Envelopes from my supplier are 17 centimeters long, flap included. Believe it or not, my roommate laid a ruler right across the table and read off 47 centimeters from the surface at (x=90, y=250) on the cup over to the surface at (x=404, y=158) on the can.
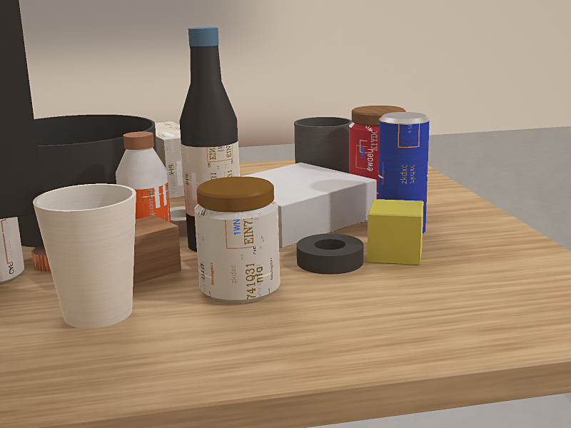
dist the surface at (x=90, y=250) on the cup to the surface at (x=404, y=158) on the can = 47 centimeters
